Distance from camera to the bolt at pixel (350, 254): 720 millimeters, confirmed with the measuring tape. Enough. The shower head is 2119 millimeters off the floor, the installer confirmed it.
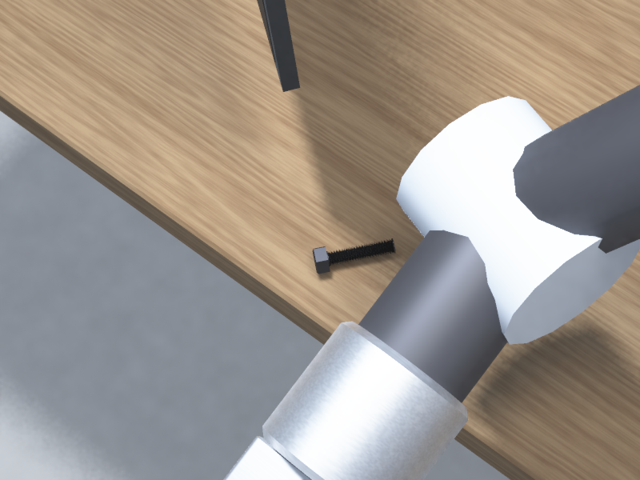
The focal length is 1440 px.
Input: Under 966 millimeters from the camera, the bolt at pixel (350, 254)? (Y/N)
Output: Y
